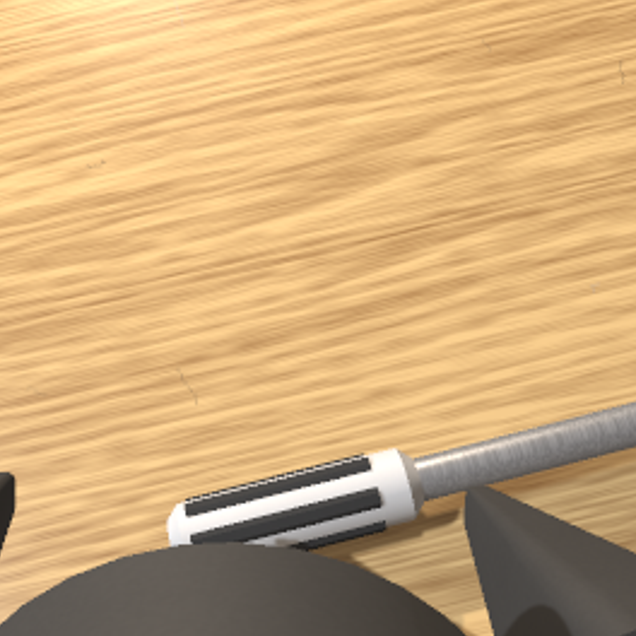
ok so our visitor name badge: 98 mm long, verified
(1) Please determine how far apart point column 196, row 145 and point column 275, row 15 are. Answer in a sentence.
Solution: The vector from point column 196, row 145 to point column 275, row 15 has a length of 50 mm.
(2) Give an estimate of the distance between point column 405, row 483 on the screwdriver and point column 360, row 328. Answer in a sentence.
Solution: Taking depth into account, point column 405, row 483 on the screwdriver and point column 360, row 328 are 48 mm apart.
